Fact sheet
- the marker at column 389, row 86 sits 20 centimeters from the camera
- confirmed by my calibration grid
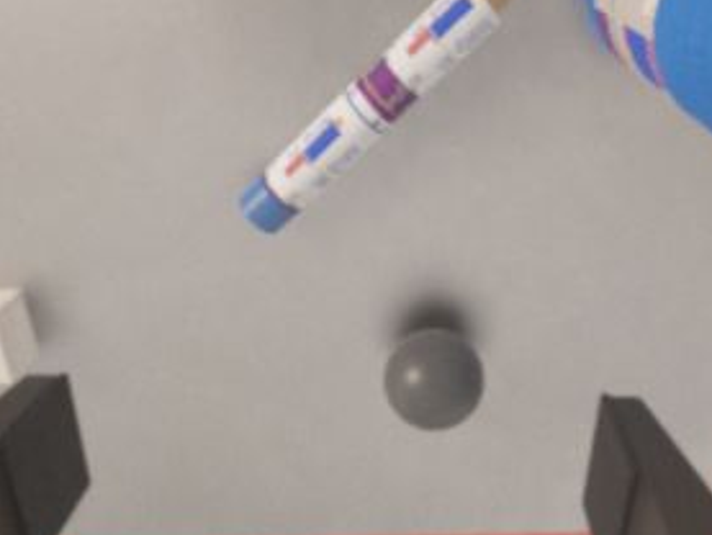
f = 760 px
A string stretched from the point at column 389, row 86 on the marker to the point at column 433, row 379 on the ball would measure 8 centimeters.
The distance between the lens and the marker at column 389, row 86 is 20 centimeters.
